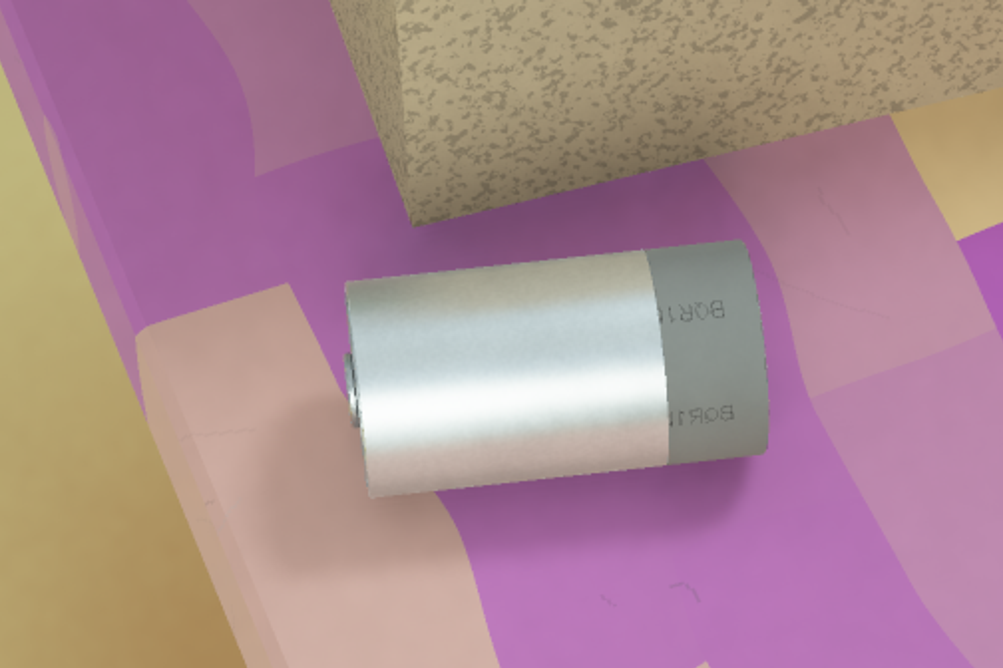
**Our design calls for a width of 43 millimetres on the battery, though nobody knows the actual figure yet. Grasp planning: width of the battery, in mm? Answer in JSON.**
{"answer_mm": 32}

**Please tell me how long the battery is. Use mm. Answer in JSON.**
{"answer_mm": 62}

